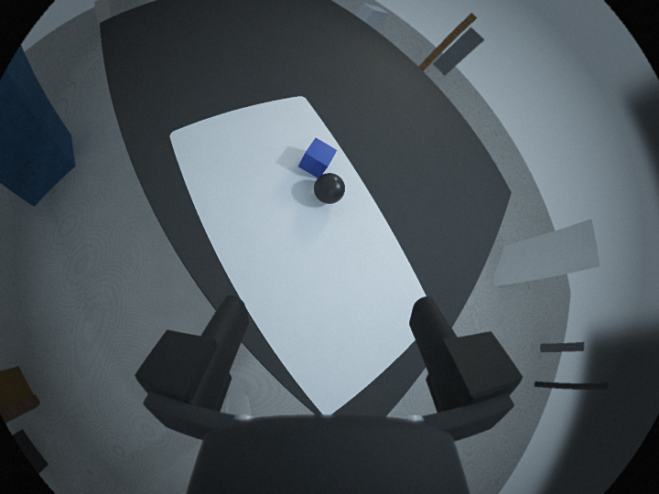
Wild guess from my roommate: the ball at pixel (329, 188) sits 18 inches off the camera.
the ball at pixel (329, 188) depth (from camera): 10.4 inches
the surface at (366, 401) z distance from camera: 10.2 inches
